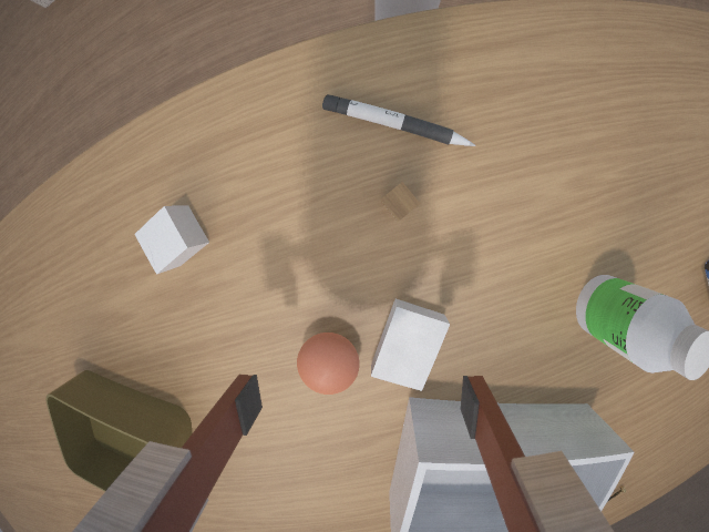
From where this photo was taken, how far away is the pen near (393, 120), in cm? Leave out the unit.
21.7
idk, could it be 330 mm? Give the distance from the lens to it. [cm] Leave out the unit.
21.7
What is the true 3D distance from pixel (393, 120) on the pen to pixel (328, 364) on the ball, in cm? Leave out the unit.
16.1
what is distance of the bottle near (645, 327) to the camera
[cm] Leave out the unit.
15.7
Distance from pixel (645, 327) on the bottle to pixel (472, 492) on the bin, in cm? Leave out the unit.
21.9
